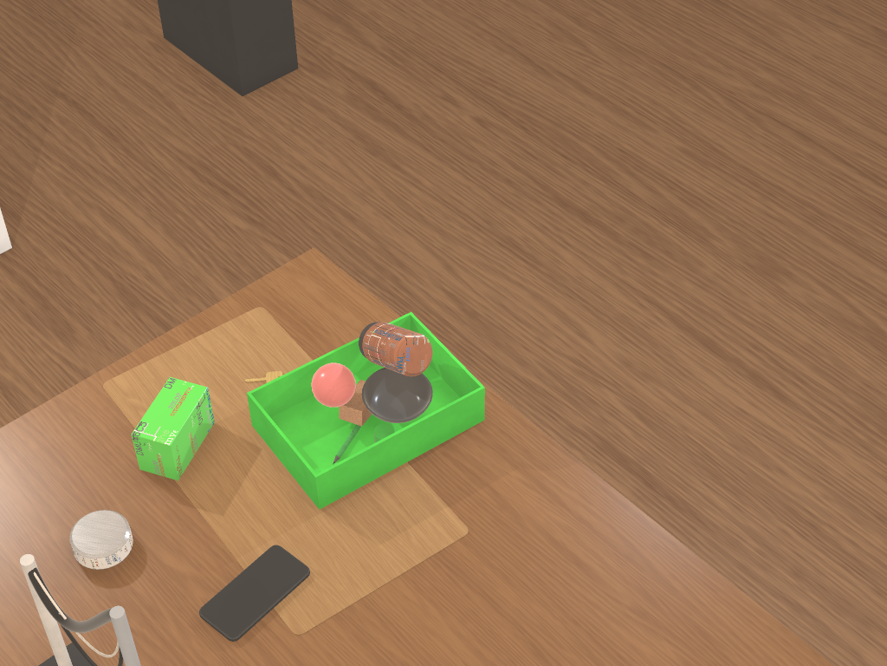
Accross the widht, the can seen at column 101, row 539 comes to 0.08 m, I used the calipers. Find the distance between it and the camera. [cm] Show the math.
Real size = 8.0 cm (from the question)
Opposite edges: (72, 548), (130, 531)
Size in pixels = √((130 - 72)² + (548 - 531)²) = 60 px
Focal length ≈ 1460 px
Depth = focal length · real size / size in pixels = 1460 · 8.0 / 60 = 194.7 cm
